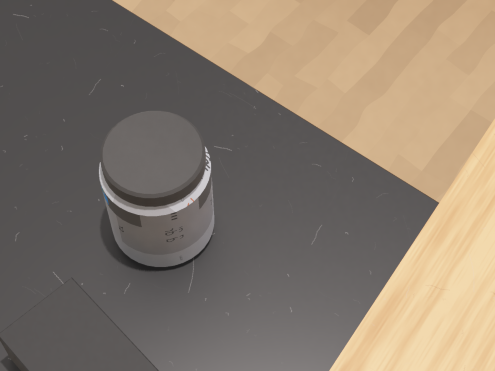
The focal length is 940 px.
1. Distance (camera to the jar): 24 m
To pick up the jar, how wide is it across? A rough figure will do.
About 3 inches.
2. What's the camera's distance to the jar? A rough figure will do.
24 m can't be right. It looks like about 24 inches.
